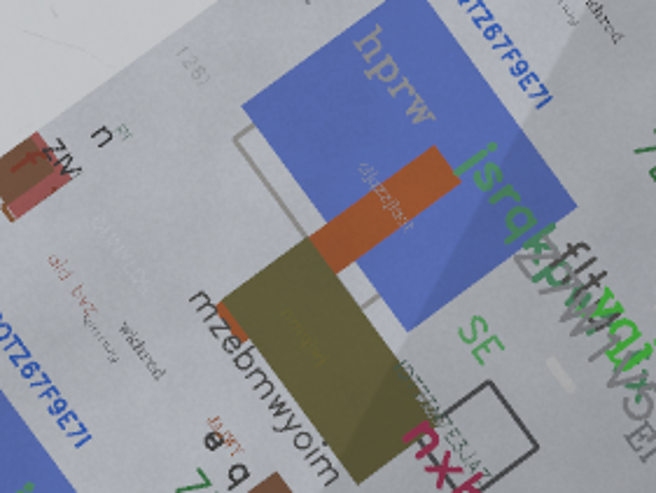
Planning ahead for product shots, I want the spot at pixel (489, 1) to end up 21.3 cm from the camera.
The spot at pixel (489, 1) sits 15.1 cm from the camera.
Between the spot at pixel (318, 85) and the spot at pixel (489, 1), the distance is 3.4 cm.
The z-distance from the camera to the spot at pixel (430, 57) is 15 cm.
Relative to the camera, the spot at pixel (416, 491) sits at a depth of 14.4 cm.
